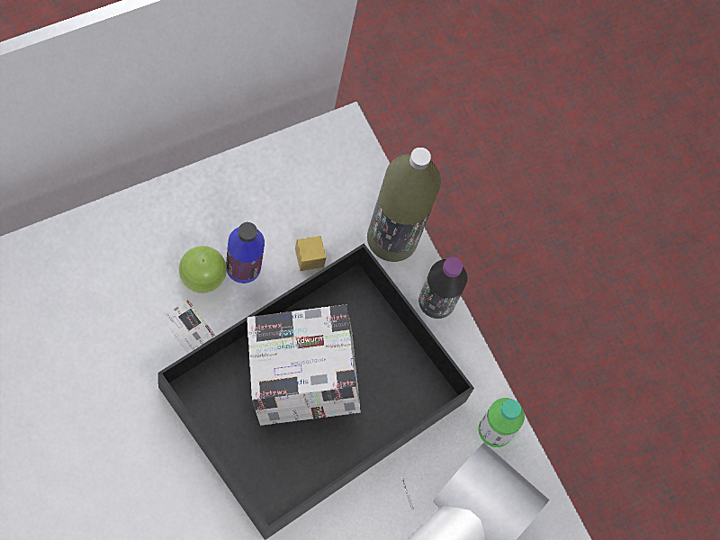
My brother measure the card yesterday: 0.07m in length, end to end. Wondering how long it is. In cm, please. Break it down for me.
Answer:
Real size ≈ 7.0 cm (from the question)
Answer: 7.0 cm
